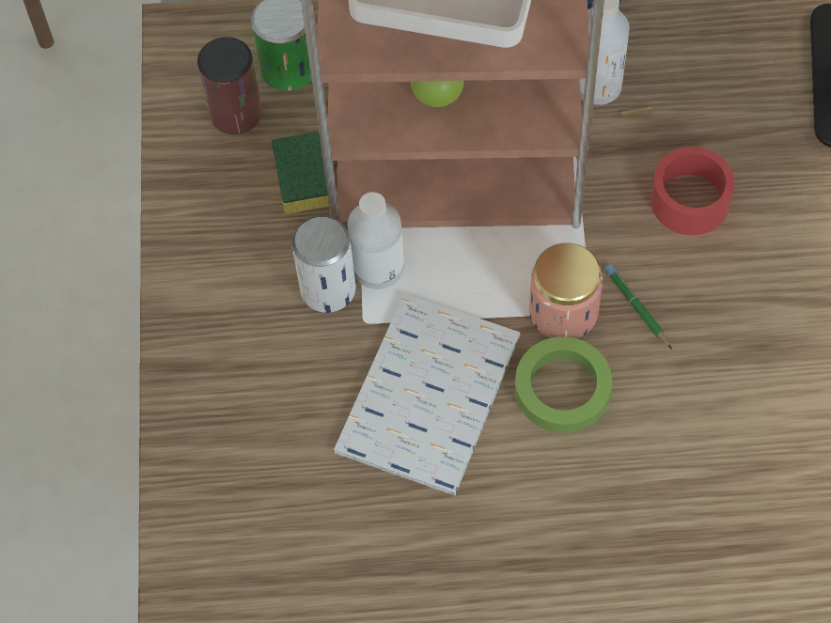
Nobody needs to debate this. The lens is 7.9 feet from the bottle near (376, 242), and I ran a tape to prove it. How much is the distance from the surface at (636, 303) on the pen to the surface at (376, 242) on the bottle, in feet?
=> 1.2 feet.
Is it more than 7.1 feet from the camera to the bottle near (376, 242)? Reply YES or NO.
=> YES.
